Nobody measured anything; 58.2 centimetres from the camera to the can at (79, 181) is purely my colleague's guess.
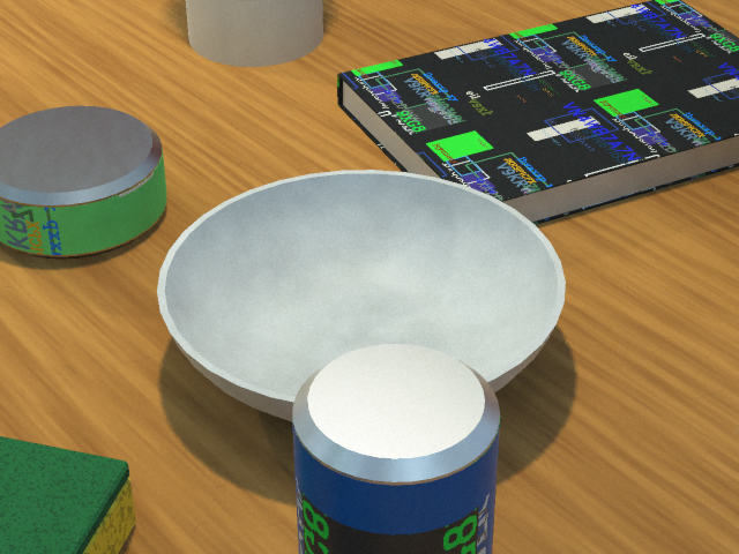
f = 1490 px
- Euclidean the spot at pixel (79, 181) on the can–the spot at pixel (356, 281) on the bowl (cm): 12.9
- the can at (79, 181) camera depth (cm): 65.1
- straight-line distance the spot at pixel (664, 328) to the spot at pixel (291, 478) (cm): 17.6
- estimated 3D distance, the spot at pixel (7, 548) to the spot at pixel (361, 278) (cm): 21.6
